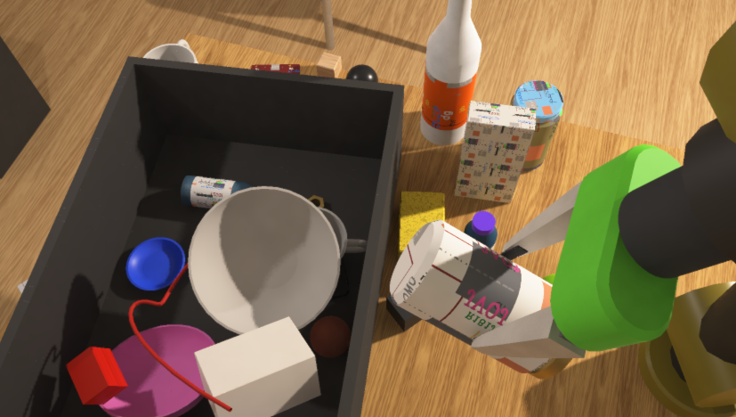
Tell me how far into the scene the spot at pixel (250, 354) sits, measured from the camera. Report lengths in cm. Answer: 72.3
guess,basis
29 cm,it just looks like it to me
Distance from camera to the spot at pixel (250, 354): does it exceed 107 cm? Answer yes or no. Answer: no
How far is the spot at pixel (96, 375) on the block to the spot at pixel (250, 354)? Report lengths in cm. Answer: 19.4
